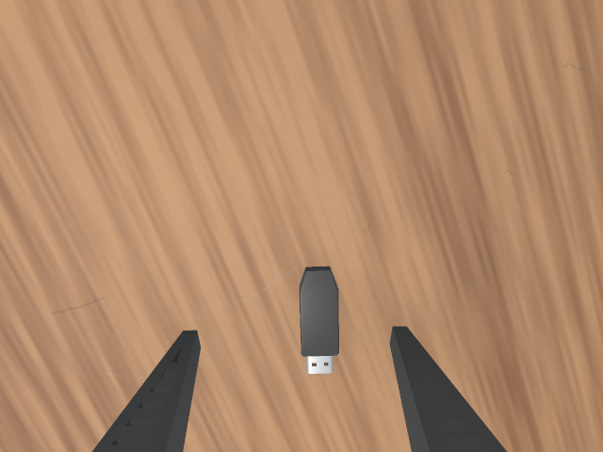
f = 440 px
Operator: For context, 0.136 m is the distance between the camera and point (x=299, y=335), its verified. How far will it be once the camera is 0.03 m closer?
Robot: 0.106 m
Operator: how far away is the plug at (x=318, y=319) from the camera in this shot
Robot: Approximately 0.128 m
